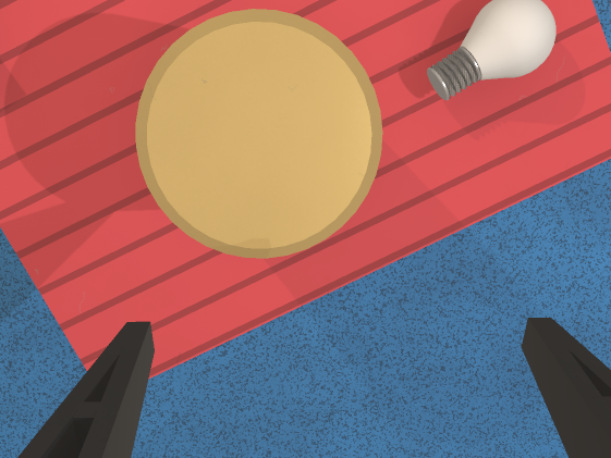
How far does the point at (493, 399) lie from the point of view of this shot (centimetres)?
about 32.9 cm
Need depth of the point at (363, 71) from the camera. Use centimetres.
about 18.6 cm
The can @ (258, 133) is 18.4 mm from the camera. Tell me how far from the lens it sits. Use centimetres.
About 18.4 cm, going by the photo. Is 18.4 mm a typo?
